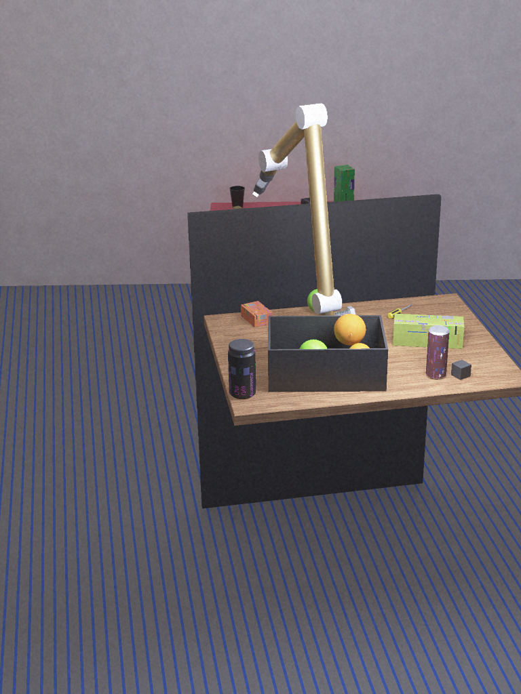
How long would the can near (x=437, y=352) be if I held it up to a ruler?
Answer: 0.14 m
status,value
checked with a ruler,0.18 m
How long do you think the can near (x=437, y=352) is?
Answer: 0.18 m
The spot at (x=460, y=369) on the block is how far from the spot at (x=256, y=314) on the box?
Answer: 0.8 m
